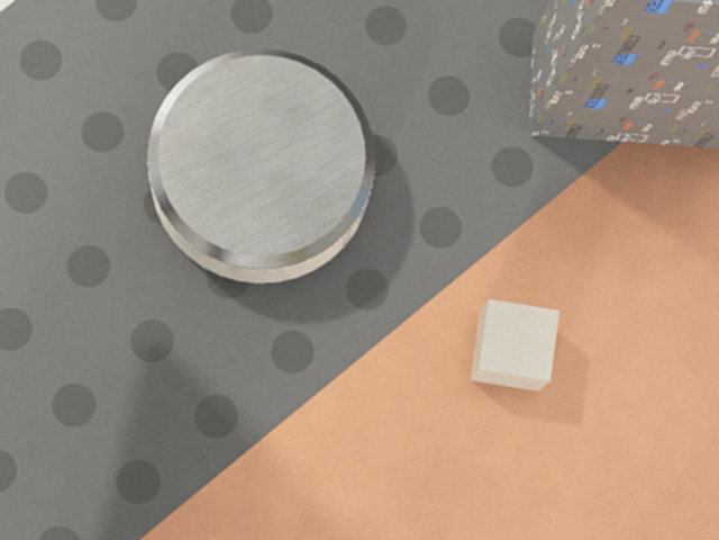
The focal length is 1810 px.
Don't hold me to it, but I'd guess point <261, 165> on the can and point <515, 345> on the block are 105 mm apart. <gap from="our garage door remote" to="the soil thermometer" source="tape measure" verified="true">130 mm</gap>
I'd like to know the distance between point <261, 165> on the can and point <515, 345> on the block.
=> 115 mm.
